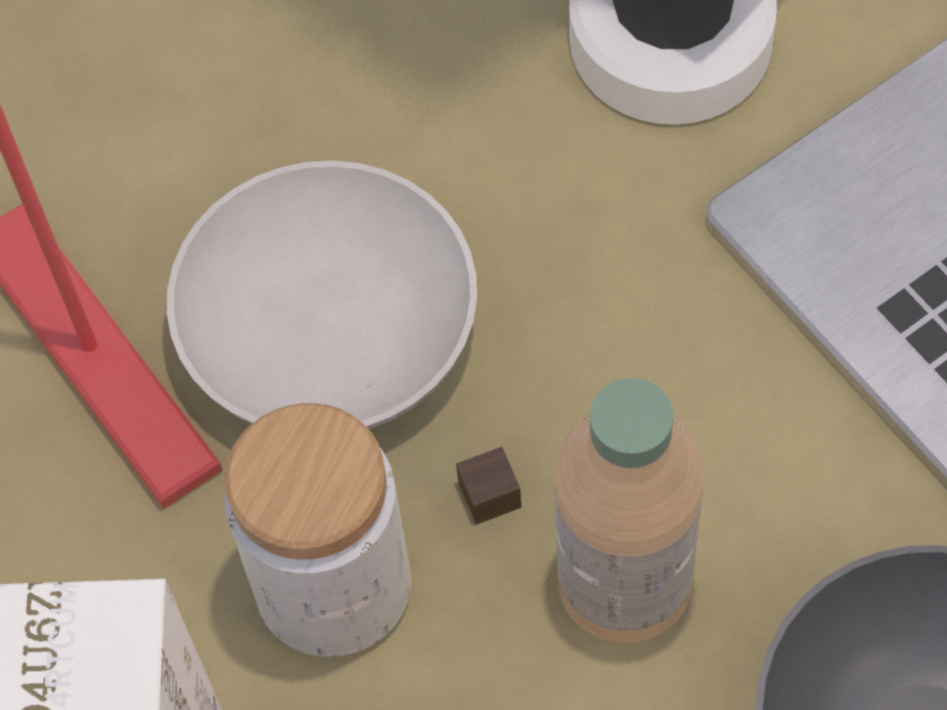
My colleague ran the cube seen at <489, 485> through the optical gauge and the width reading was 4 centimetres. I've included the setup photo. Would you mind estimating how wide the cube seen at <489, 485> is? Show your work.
Real span = 4.0 cm (your figure)
Answer: 4.0 cm
